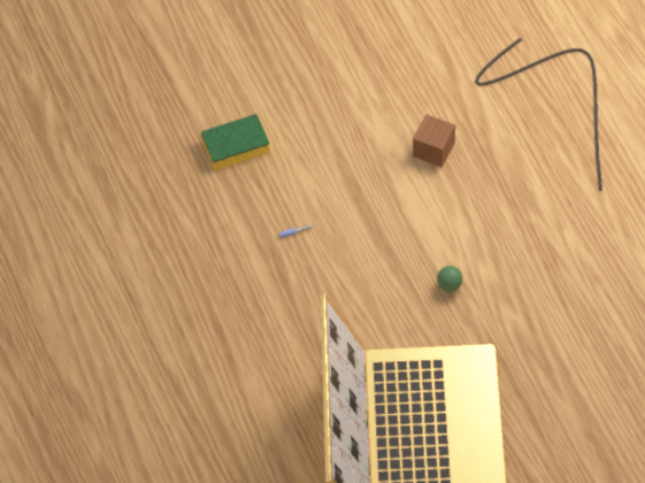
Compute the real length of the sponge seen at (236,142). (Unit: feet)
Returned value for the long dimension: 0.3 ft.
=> 0.3
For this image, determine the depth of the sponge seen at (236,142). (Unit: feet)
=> 10.3
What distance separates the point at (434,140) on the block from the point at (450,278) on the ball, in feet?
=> 0.8
